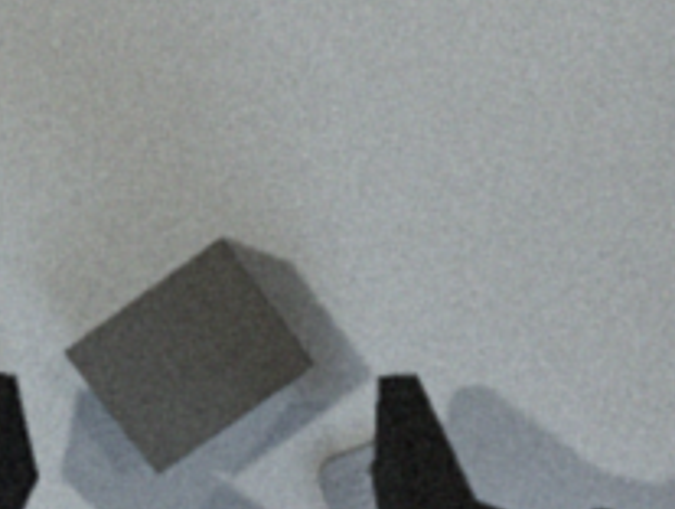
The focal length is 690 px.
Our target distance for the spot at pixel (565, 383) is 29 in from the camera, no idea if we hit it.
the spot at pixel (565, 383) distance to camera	5.8 in.
